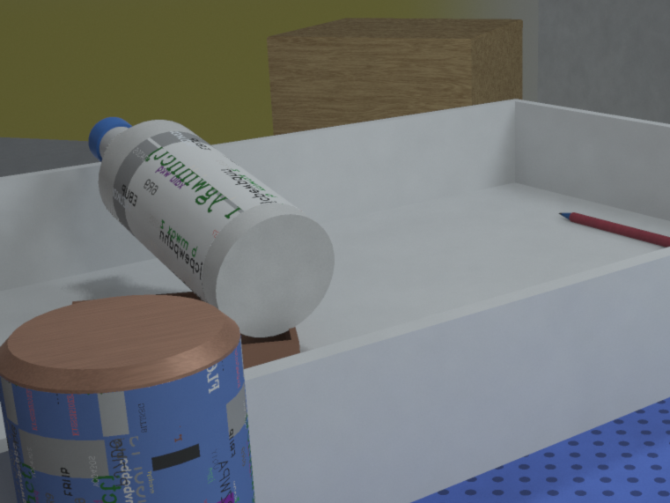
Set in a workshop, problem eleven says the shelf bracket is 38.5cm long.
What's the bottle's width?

~6.5cm

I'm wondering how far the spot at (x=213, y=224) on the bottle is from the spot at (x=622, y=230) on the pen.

~35.7cm

